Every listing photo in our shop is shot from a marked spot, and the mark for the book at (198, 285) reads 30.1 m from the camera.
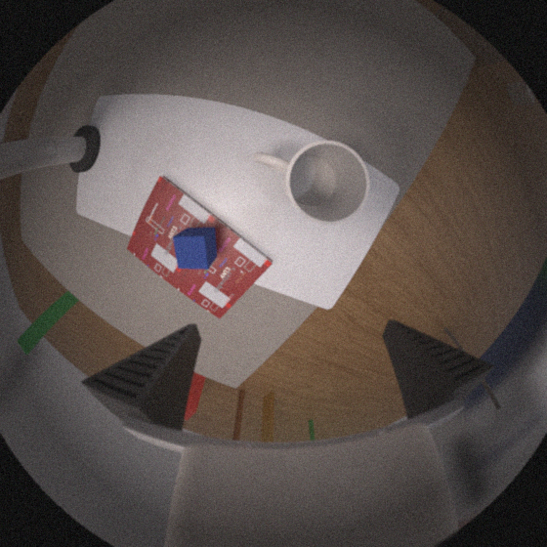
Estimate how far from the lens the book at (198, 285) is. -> About 30.1 cm, going by the photo. Is 30.1 m a typo?
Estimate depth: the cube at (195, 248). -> 22.5 cm.
